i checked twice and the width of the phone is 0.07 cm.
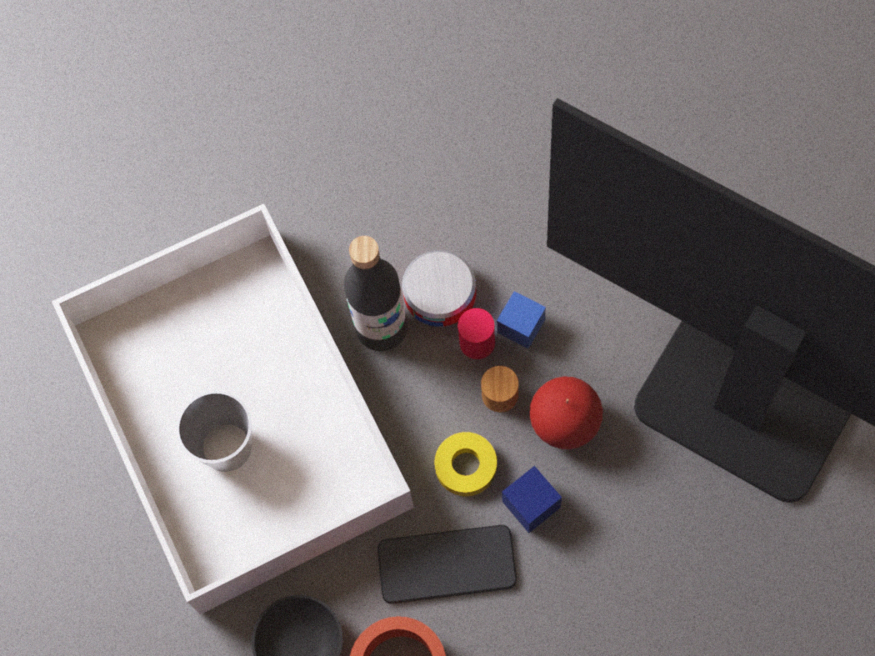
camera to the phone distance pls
1.78 m
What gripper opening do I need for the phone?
That 0.07 cm doesn't fit this picture. I'd estimate 0.07 m.
